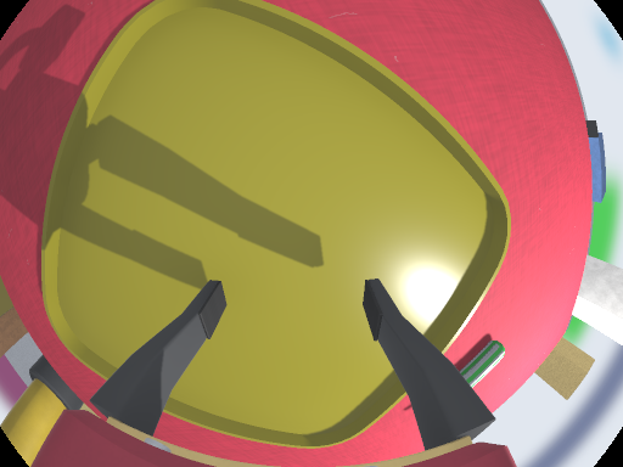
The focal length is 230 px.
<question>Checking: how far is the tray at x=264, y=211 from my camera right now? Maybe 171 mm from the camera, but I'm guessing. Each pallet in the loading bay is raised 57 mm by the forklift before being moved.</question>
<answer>110 mm from the camera.</answer>
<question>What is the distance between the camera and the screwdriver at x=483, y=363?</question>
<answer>Roughly 164 mm from the viewpoint.</answer>
